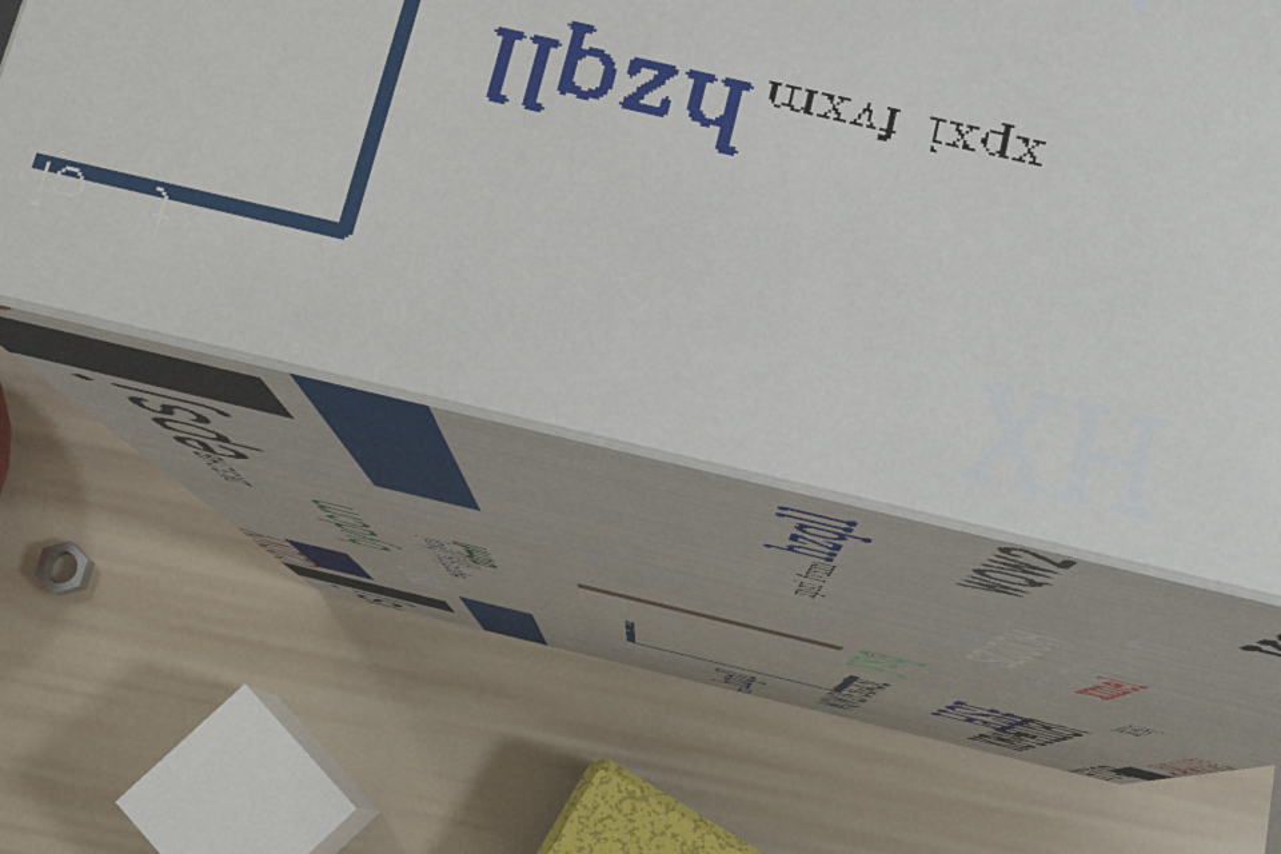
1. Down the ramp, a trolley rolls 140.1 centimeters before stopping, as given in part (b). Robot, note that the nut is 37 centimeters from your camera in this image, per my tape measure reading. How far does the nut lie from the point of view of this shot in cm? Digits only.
37
